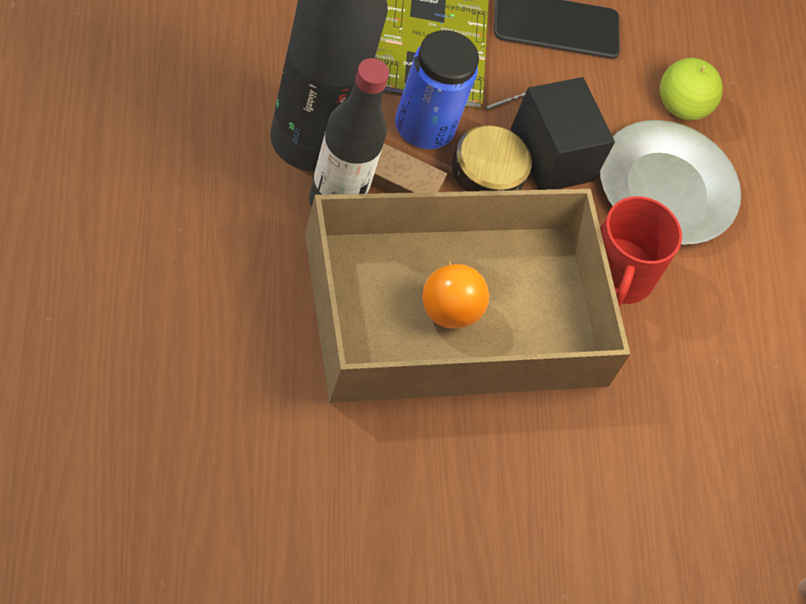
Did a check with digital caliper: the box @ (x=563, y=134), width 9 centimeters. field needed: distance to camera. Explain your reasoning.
Real size = 9.0 cm (given)
Endpoints: (528, 149), (602, 115)
Size in the image = √((602 − 528)² + (149 − 115)²) = 81 px
Focal length ≈ 1640 px
Depth = focal length × real size / size in the image = 1640 × 9.0 / 81 = 182.2 cm
